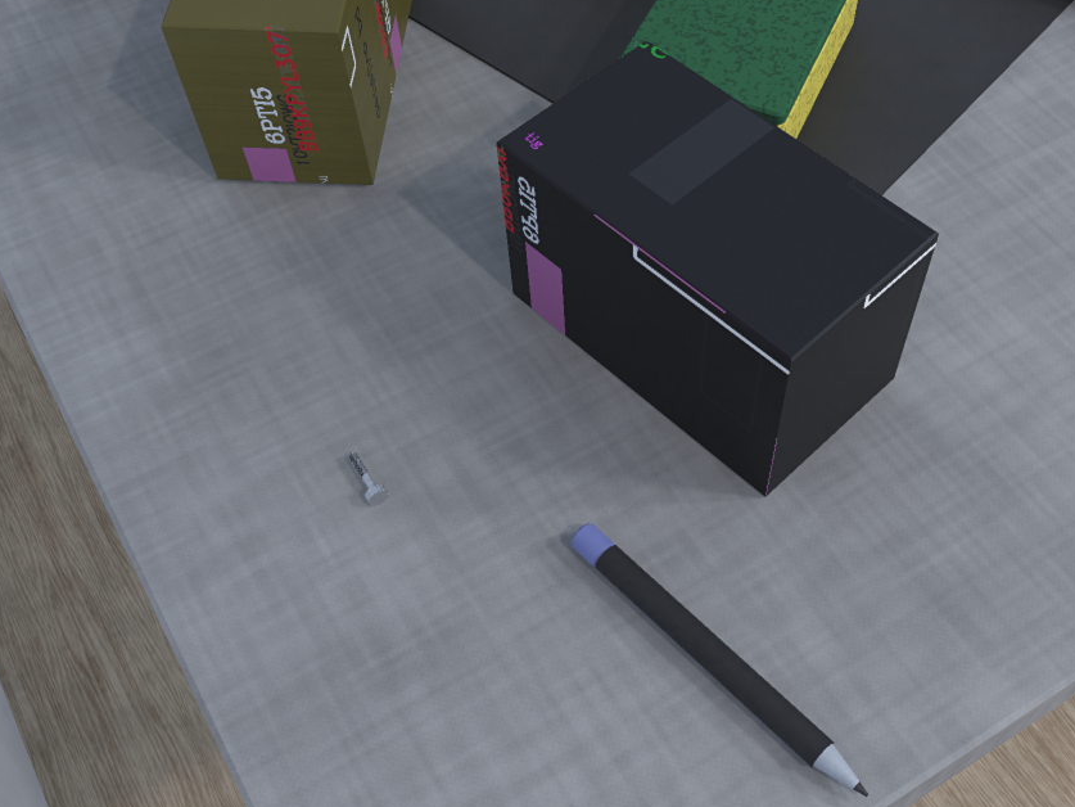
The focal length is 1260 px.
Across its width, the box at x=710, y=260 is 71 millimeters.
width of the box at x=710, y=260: 71 millimeters
